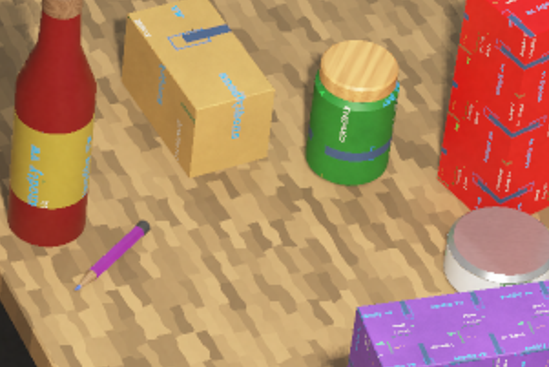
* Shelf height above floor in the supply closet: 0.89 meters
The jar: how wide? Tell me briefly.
I'd say 0.06 meters.
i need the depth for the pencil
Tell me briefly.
I'd say 2.94 meters.
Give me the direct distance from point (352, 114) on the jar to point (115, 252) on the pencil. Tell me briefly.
It comes to 0.21 meters.
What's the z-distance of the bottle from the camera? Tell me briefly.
Estimated at 2.87 meters.
